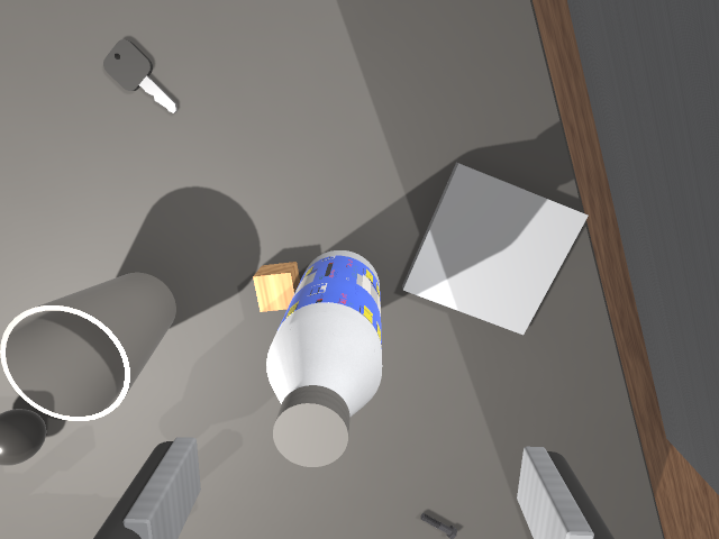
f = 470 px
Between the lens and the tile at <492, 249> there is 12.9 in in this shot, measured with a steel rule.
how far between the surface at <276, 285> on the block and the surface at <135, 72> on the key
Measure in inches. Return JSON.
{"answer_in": 6.6}

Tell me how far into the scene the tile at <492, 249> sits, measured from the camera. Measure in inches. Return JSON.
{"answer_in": 12.9}

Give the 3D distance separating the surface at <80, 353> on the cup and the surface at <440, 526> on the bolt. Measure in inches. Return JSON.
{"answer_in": 12.7}

